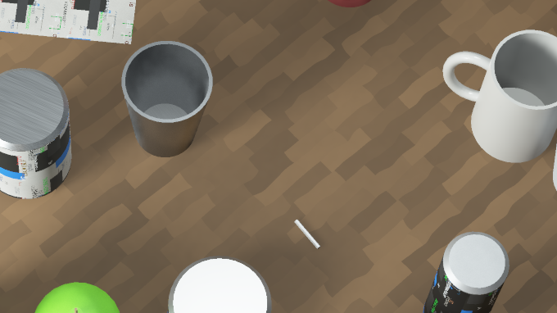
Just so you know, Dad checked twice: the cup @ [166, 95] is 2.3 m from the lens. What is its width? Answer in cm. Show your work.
Distance from the camera ≈ 230.0 cm (as stated)
Opposite edges: (122, 82), (203, 112)
Size in pixels = sqrt((203 - 122)^2 + (112 - 82)^2) = 86 px
Focal length ≈ 2120 px
Physical size = distance from the camera * size in pixels / focal length = 230.0 * 86 / 2120 = 9.3 cm
